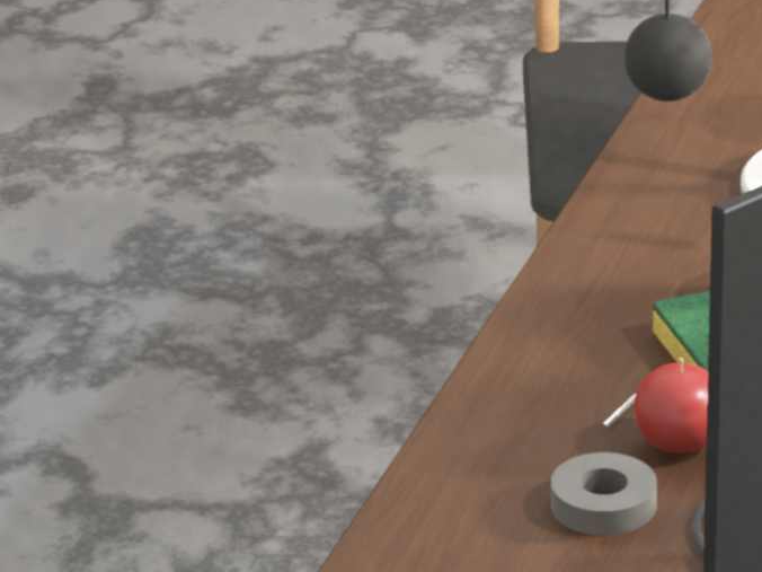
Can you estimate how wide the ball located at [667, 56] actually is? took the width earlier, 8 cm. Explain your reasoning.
Real size = 8.0 cm (from the question)
No estimate is needed, so the answer is 8.0 cm.
